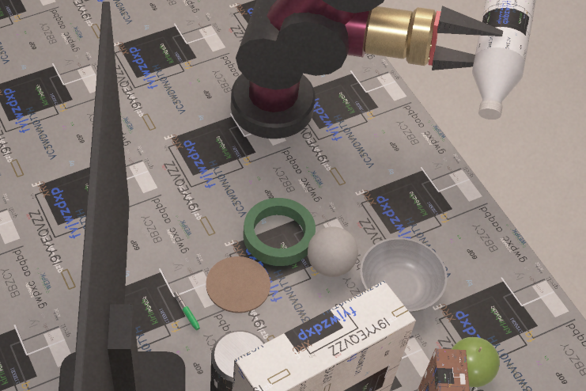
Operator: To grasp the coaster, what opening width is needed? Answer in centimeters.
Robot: 9.2 cm
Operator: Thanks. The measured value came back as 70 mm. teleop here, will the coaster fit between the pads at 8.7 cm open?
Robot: yep
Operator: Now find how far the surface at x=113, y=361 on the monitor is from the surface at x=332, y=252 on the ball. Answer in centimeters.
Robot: 32.5 cm
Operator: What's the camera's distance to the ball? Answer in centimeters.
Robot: 106.7 cm
